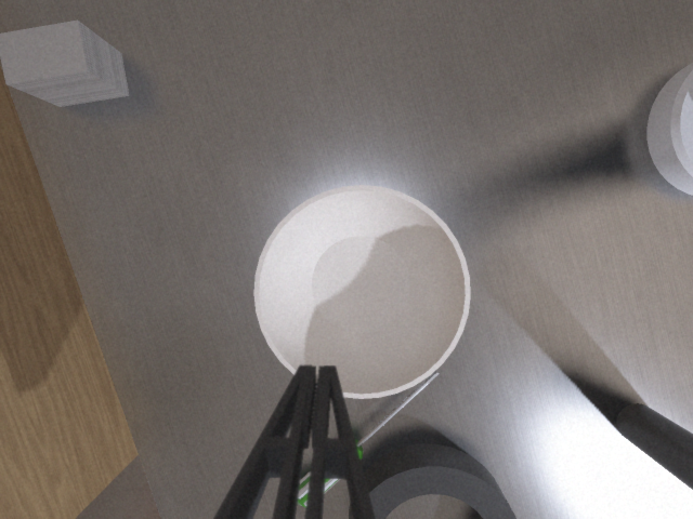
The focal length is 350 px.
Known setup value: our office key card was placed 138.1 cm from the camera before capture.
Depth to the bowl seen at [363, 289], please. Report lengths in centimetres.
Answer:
23.5 cm or so.
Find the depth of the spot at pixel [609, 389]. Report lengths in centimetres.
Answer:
23.9 cm or so.
